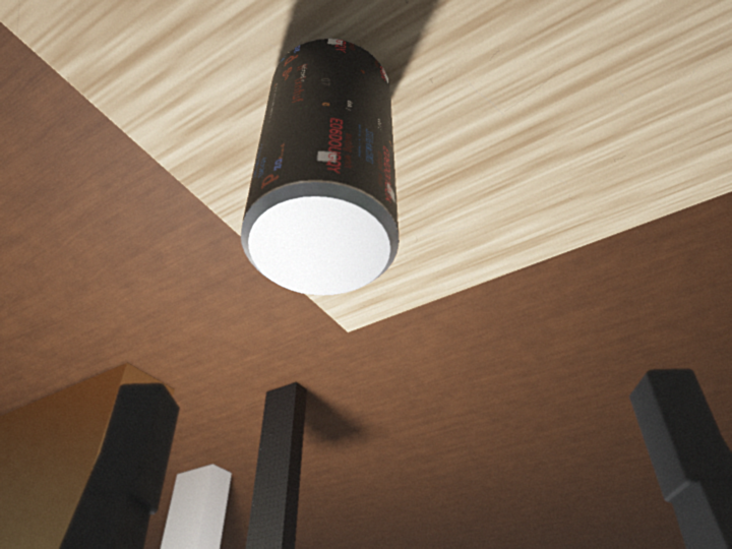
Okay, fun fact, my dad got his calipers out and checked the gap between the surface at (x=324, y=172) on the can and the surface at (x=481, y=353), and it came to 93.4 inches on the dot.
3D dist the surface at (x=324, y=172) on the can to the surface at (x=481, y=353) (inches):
93.4
